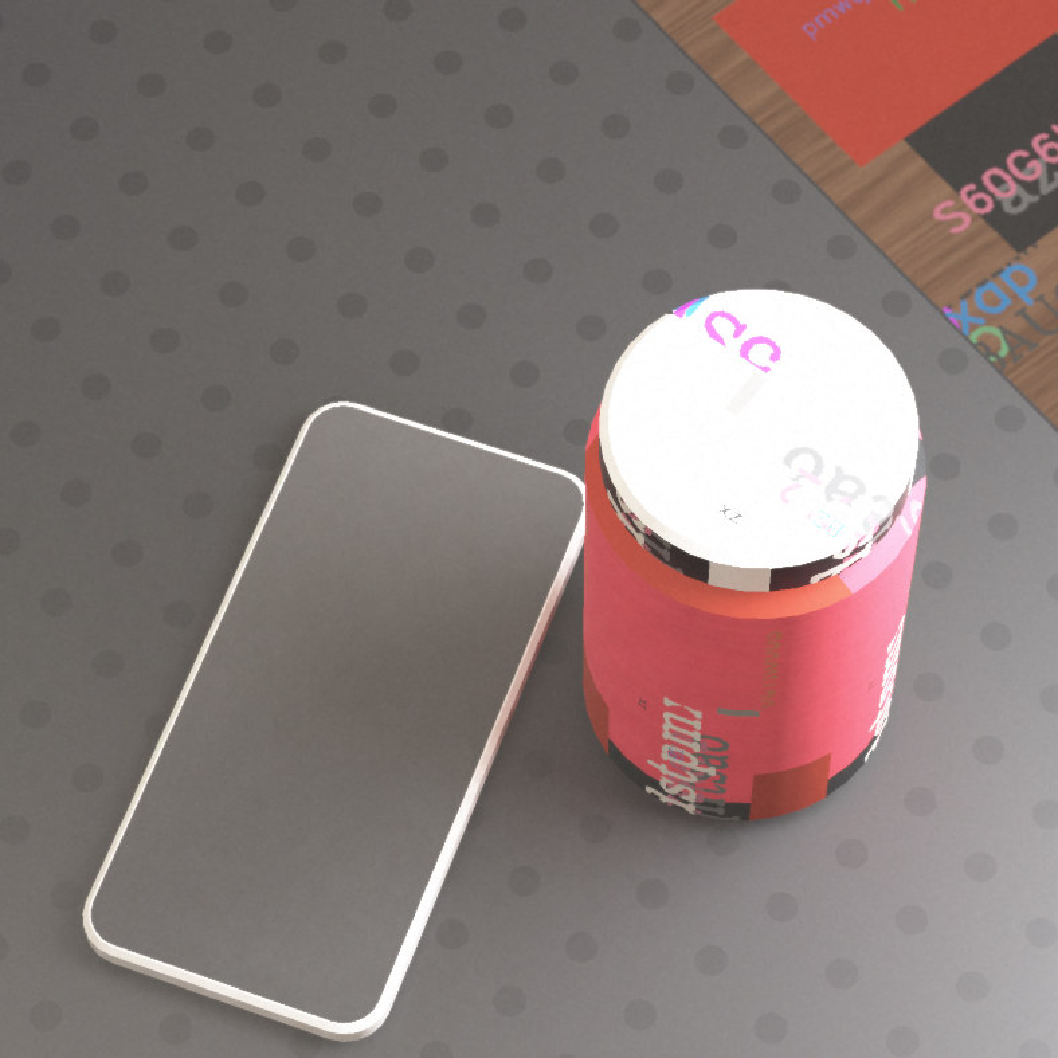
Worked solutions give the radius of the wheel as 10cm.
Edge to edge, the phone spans 7.7cm.
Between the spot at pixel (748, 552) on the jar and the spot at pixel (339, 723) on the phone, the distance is 15.7cm.
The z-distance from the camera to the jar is 88.7cm.
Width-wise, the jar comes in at 7.3cm.
